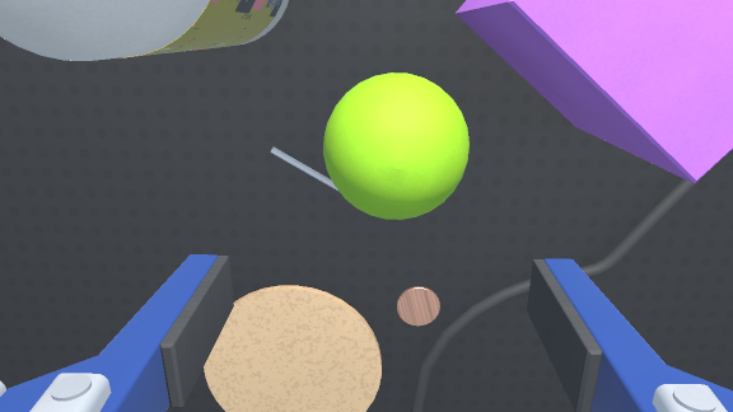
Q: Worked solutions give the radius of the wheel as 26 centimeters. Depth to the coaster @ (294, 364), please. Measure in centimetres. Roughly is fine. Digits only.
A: 27
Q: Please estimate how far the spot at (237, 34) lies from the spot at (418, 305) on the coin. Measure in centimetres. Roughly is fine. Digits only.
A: 15
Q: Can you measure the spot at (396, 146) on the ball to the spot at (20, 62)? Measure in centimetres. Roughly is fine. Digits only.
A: 17
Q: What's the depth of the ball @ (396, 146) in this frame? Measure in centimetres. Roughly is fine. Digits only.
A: 18
